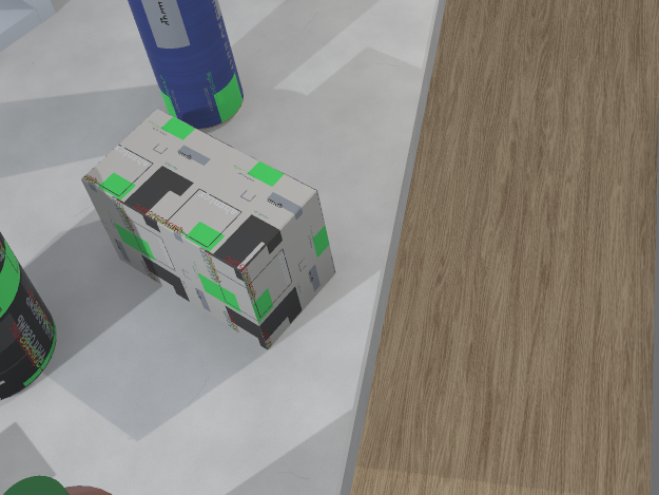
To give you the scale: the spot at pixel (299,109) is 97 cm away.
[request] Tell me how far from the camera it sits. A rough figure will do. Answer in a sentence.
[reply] The distance between the lens and the spot at pixel (299,109) is 97 cm.
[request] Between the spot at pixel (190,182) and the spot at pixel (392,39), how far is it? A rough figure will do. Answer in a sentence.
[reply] Measured in 3D, the distance from the spot at pixel (392,39) to the spot at pixel (190,182) is 31 cm.
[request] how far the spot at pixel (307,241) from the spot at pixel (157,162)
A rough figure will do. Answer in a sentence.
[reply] A straight line from the spot at pixel (307,241) to the spot at pixel (157,162) would be 13 cm long.
